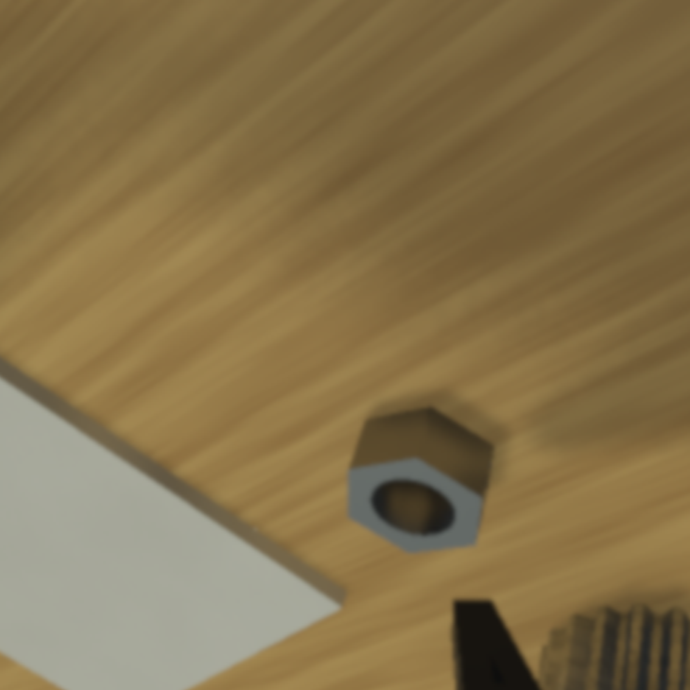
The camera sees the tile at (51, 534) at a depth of 177 mm.
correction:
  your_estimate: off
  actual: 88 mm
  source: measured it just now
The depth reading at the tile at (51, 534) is 88 mm.
